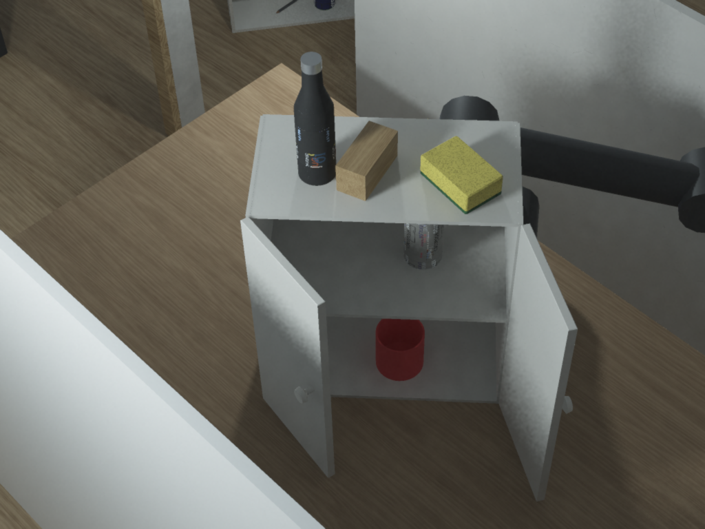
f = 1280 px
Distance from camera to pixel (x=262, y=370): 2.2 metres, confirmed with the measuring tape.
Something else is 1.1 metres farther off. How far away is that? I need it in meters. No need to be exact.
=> 3.3 metres.
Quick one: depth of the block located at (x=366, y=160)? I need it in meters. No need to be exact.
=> 1.9 metres.
